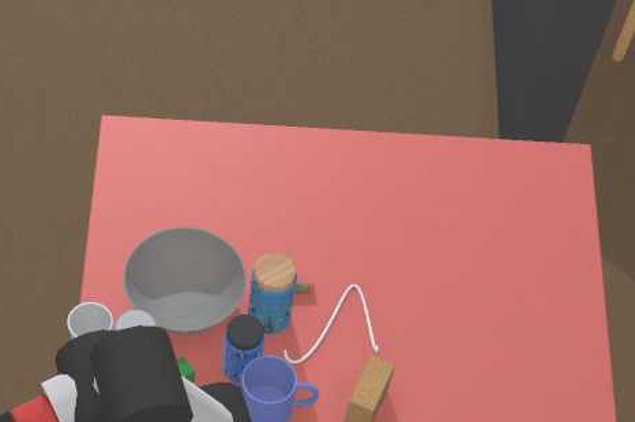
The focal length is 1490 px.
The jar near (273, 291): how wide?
About 0.07m.
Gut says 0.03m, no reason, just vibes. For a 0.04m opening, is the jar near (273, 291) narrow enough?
No.
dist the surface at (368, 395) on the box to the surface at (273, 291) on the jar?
About 0.21m.
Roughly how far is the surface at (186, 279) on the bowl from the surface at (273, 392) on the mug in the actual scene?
About 0.24m.
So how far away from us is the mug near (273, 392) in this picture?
About 2.29m.
